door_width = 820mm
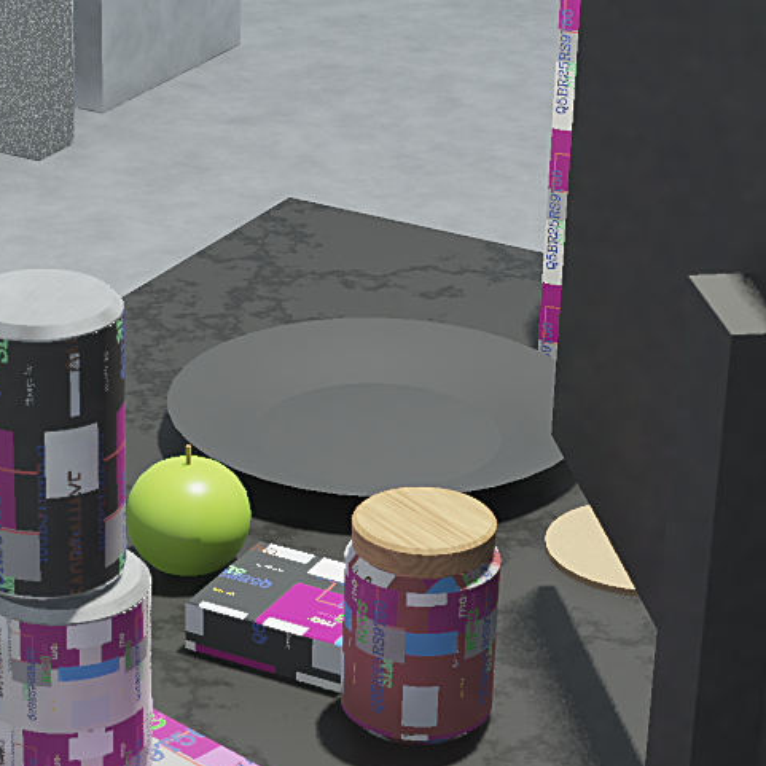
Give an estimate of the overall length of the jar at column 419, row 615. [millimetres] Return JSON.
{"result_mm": 115}
